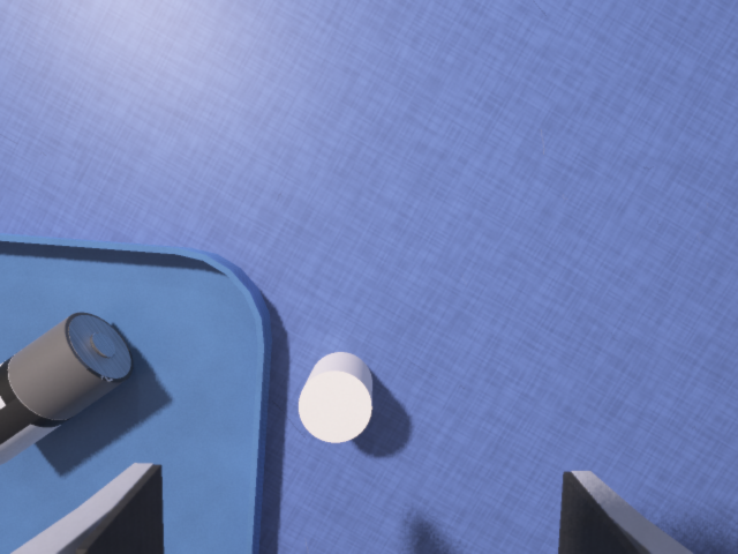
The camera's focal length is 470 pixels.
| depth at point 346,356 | 20.1cm |
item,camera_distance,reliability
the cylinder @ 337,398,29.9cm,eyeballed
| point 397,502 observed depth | 21.1cm |
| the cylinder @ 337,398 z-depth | 17.7cm |
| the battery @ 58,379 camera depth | 17.3cm |
